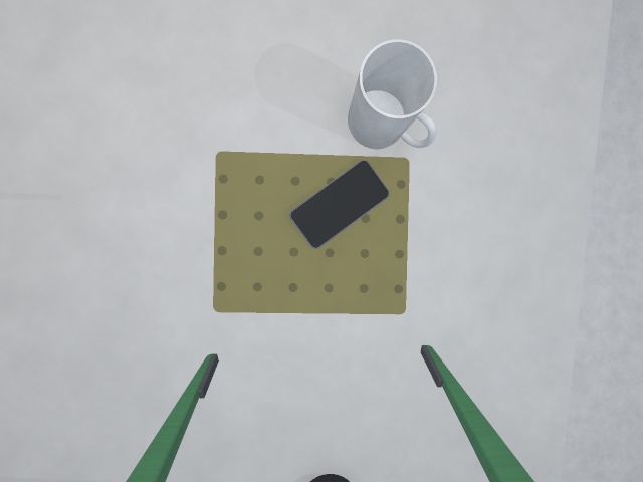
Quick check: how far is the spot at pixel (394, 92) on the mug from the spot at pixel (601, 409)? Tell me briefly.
About 1719 mm.
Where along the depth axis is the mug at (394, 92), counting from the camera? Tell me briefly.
About 367 mm.
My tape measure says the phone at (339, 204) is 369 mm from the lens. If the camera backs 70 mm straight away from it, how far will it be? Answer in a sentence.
It works out to 439 mm.
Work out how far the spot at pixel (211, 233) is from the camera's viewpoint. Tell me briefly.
371 mm.
